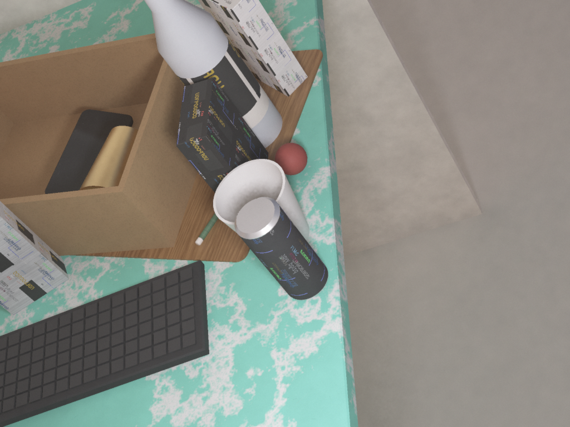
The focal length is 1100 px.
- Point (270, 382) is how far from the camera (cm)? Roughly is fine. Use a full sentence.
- The range from the camera to point (270, 382) is 119 cm.
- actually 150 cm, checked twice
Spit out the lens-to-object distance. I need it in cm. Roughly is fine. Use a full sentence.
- Along the camera's viewing axis, point (270, 382) is 150 cm out.
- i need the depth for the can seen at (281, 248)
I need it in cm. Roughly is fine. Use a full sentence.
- The depth of the can seen at (281, 248) is 146 cm.
